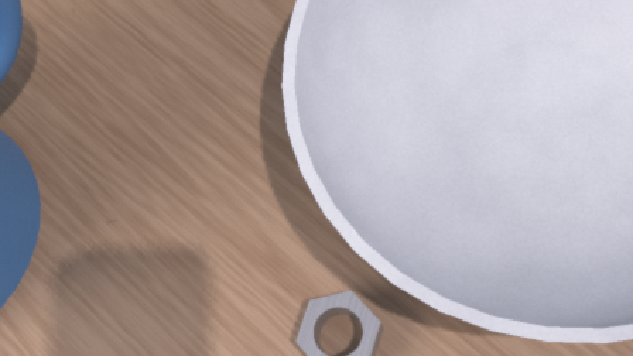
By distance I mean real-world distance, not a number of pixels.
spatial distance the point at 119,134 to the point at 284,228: 6 cm
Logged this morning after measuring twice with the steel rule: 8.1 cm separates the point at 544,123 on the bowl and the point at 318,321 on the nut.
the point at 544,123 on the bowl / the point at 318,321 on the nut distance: 8.1 cm
